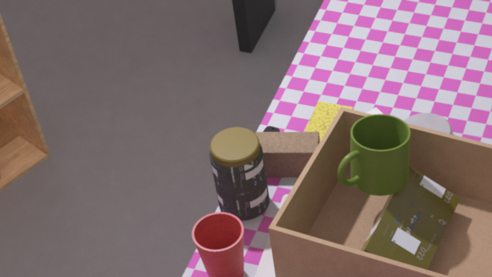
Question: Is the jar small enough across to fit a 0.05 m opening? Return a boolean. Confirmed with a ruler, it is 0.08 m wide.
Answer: False

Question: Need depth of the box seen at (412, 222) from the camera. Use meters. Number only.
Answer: 1.64

